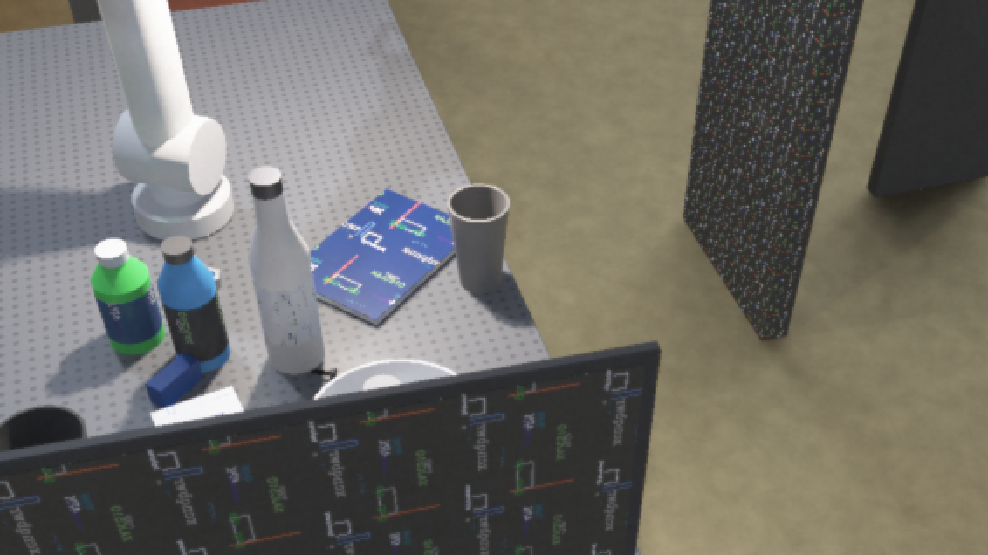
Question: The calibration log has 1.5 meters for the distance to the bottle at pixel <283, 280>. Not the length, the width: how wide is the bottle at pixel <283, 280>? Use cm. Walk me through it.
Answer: Depth ≈ 150.0 cm (your figure)
Opposite edges: (251, 276), (309, 264)
Size in pixels = √((309 - 251)² + (276 - 264)²) = 59 px
Focal length ≈ 1190 px
Physical size = depth × size in pixels / focal length = 150.0 × 59 / 1190 = 7.4 cm
